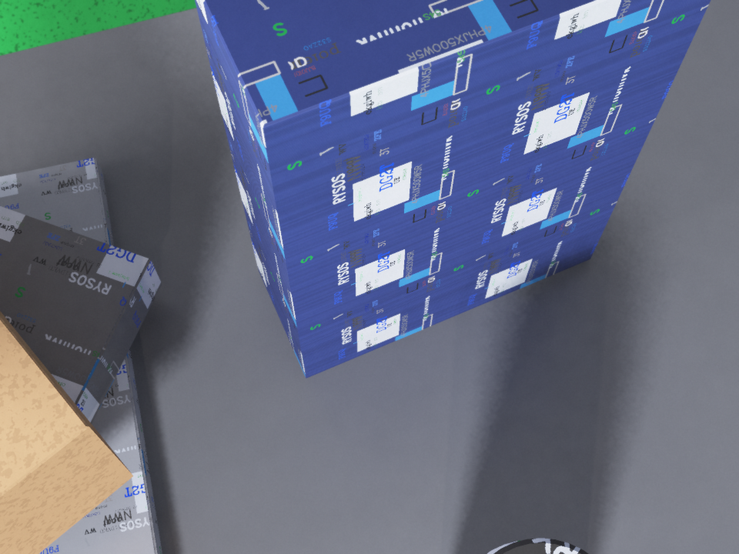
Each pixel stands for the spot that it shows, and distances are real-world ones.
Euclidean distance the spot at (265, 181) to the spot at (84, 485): 15 cm.
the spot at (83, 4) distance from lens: 137 cm.
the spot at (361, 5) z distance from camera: 31 cm.
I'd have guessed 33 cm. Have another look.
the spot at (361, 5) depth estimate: 31 cm.
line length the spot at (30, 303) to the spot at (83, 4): 100 cm.
